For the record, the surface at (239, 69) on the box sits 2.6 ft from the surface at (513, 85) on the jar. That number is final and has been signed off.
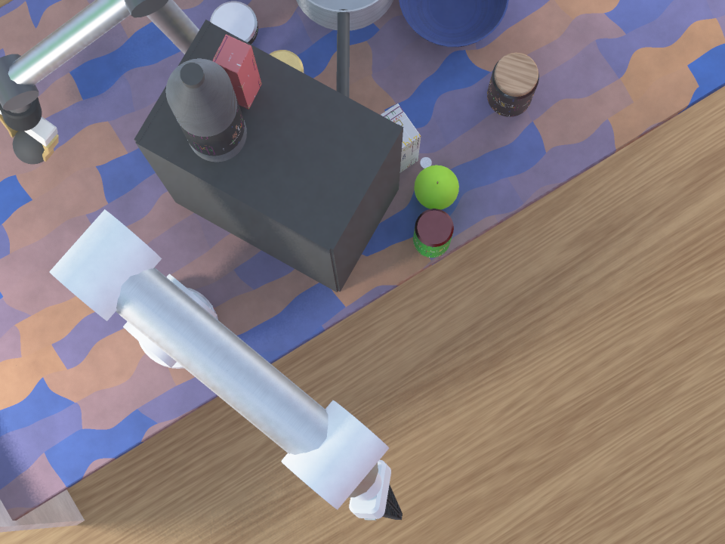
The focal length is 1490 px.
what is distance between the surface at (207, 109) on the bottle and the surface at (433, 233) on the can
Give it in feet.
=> 2.6 ft.
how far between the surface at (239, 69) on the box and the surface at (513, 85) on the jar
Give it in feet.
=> 2.6 ft.
